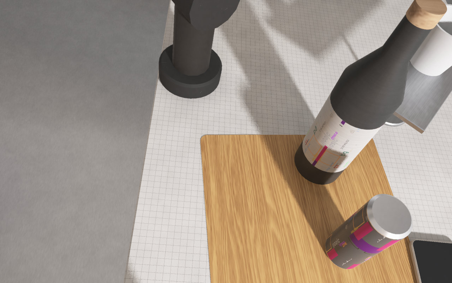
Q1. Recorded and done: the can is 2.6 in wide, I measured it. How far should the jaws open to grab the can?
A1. 2.6 in

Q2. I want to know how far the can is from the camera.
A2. roughly 20.5 in

